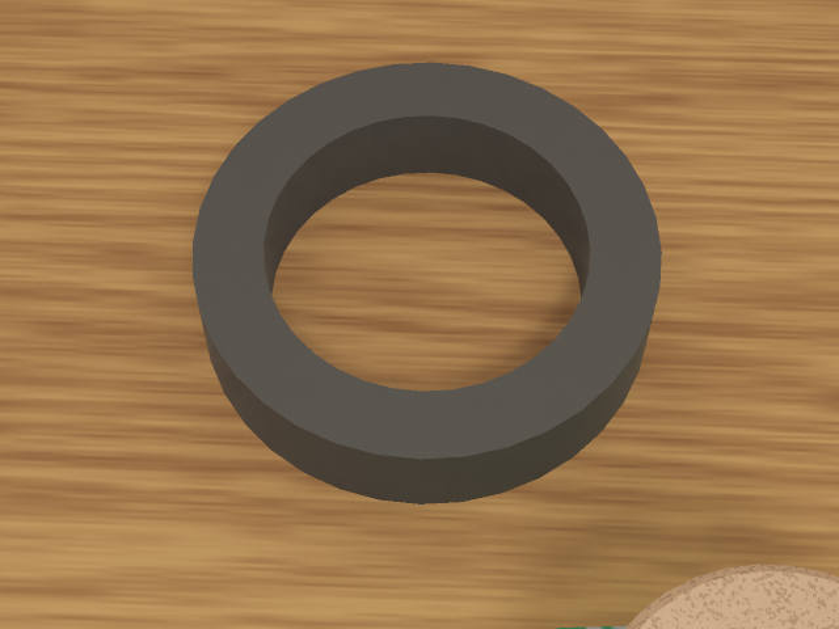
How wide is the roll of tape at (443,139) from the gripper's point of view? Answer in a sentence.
The roll of tape at (443,139) measures 107 millimeters across.
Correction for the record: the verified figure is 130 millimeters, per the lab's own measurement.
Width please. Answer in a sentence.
The physical width of the roll of tape at (443,139) comes out to 130 millimeters.
